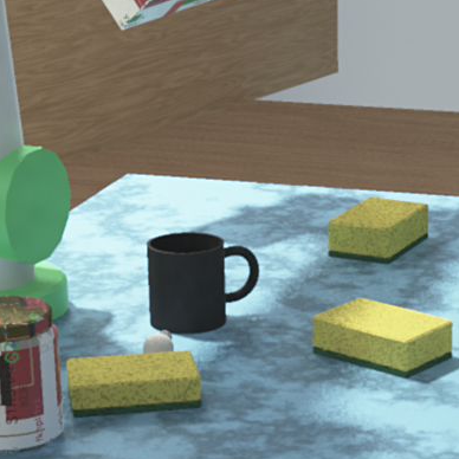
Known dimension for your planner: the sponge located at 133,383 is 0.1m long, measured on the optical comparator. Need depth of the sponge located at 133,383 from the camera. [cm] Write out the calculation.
True span = 10.0 cm (as stated)
Edges: (68, 388), (200, 378)
Span in the image = sqrt((200 - 68)^2 + (388 - 378)^2) = 132 px
Focal length ≈ 1820 px
Depth = focal length * true span / span in the image = 1820 * 10.0 / 132 = 137.9 cm
